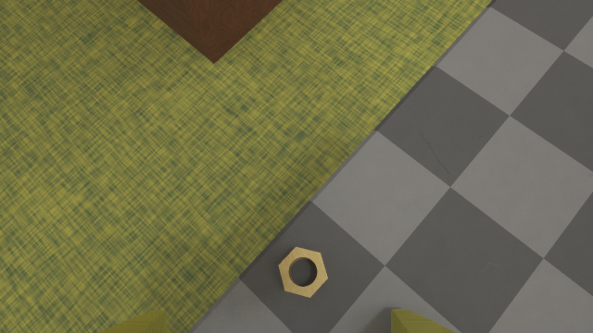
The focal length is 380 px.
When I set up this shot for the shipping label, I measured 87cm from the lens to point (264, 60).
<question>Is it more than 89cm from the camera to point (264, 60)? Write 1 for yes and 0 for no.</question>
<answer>0</answer>
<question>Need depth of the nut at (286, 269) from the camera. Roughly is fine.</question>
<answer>13cm</answer>
